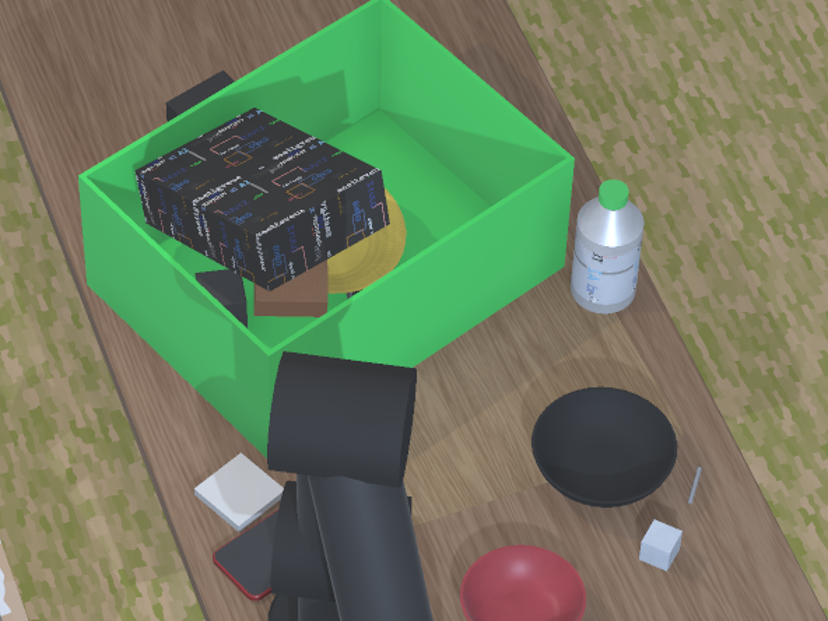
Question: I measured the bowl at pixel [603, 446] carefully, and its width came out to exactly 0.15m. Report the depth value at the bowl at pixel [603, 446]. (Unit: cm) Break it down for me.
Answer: True span = 15.0 cm (your figure)
Endpoints: (532, 447), (676, 447)
Span in pixels = 676 - 532 = 144 px
Focal length ≈ 3320 px
Distance = focal length × true span / span in pixels = 3320 × 15.0 / 144 = 345.8 cm
